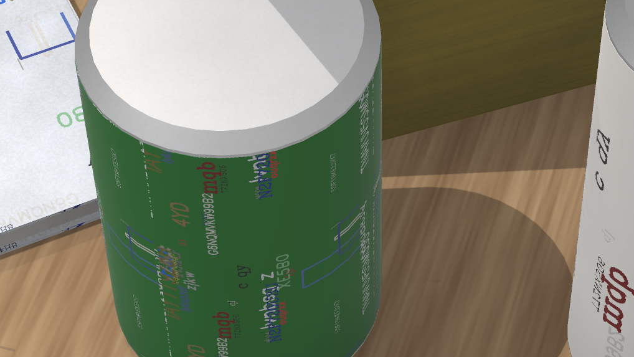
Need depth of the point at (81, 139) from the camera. approximately 0.624 m
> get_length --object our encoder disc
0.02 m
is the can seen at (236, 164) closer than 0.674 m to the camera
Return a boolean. true
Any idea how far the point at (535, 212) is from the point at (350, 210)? approximately 0.1 m
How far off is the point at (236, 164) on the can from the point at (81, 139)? approximately 0.138 m
